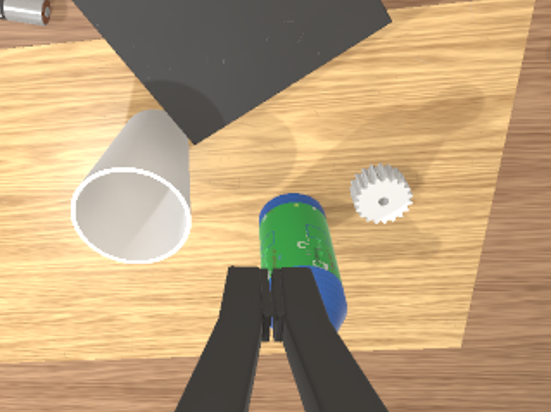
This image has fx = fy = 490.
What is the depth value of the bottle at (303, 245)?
398 millimetres

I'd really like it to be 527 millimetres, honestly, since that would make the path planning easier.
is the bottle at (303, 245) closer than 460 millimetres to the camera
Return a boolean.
True

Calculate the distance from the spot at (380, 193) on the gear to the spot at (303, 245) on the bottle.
88 millimetres

